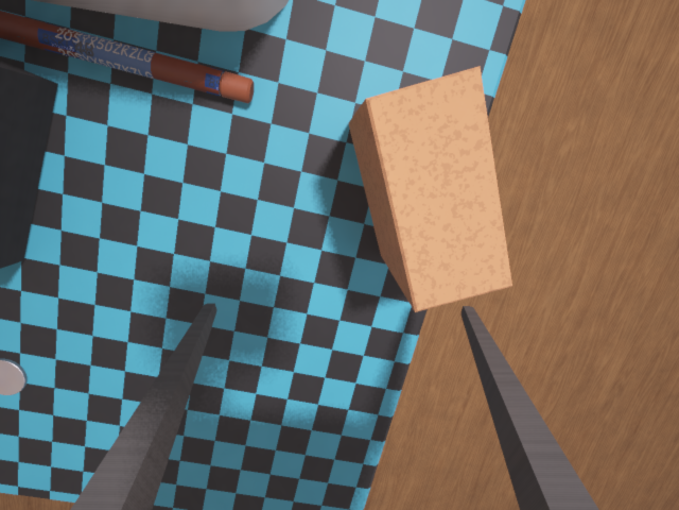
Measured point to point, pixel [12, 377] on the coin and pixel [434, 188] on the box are 22.9 cm apart.
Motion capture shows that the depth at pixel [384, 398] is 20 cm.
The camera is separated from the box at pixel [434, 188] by 10.2 cm.
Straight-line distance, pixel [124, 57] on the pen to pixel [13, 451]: 21.6 cm.
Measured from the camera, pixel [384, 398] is 20 cm away.
